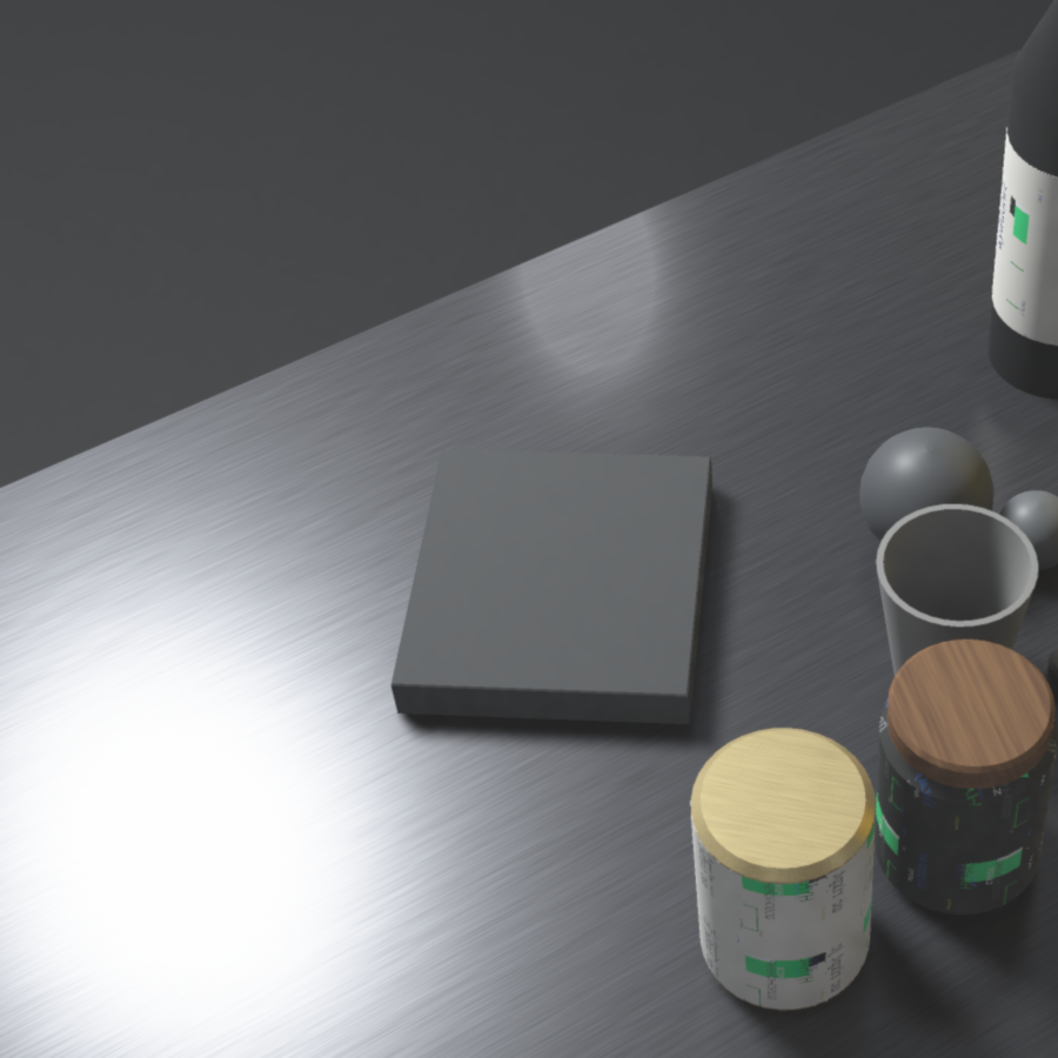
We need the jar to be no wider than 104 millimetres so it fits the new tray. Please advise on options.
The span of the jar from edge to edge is 72 millimetres.
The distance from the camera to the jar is 836 millimetres.
